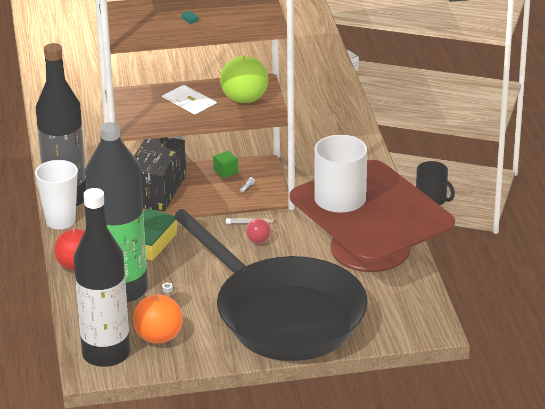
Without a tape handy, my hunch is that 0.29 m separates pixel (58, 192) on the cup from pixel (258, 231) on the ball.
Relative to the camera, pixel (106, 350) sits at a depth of 2.97 m.
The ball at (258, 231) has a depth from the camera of 3.23 m.
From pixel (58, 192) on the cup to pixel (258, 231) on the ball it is 0.35 m.
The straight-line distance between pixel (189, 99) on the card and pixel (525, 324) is 1.34 m.
